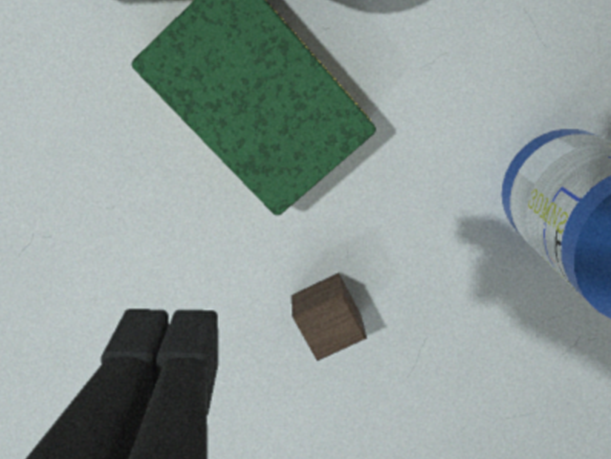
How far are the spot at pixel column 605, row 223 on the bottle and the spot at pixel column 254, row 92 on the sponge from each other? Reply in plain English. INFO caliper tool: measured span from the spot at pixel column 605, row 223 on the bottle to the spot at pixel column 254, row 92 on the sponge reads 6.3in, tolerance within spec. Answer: 6.3in, going by the figure you gave.
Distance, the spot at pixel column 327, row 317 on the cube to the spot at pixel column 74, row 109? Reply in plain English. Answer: Straight line: 6.5in.
